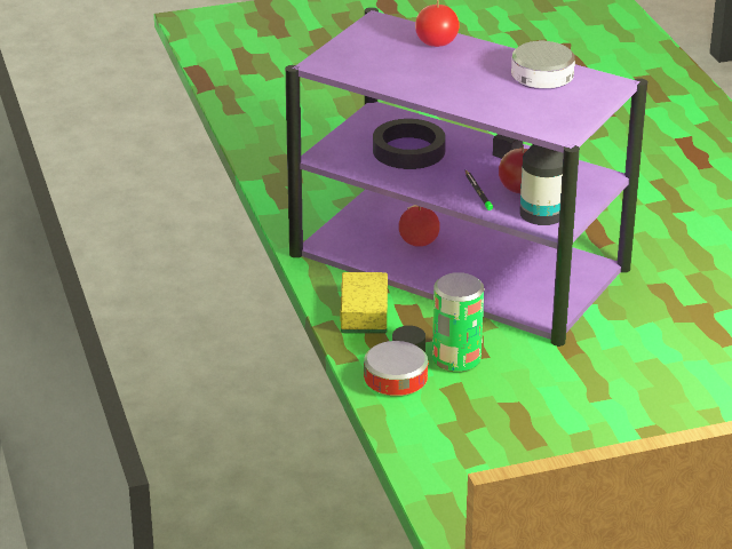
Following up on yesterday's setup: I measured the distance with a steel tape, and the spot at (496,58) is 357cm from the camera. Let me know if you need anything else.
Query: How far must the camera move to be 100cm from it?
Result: That would be 257cm.
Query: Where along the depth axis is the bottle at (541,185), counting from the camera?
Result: Depth: 341cm.
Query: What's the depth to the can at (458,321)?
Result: 338cm.
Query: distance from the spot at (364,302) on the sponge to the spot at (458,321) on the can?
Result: Straight line: 23cm.
